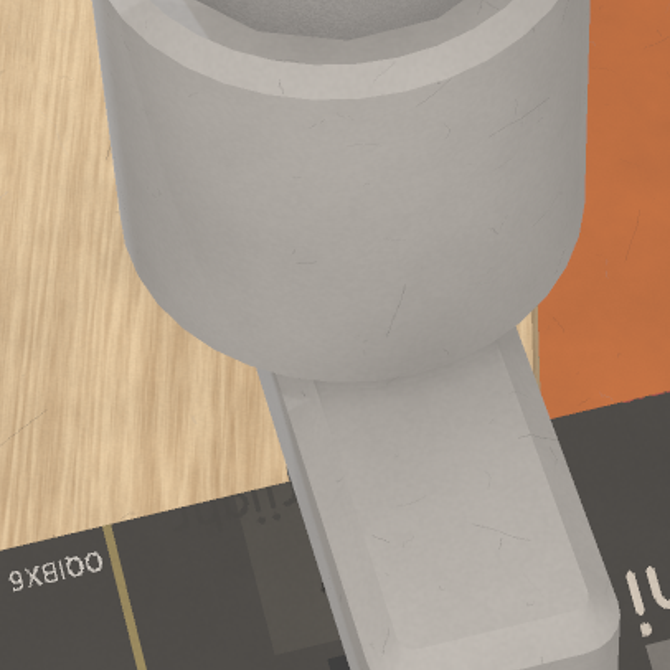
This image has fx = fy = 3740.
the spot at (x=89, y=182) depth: 94 centimetres
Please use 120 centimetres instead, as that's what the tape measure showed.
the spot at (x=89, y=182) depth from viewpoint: 120 centimetres
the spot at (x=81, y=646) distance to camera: 79 centimetres
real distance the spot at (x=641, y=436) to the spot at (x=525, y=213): 20 centimetres
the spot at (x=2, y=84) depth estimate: 122 centimetres
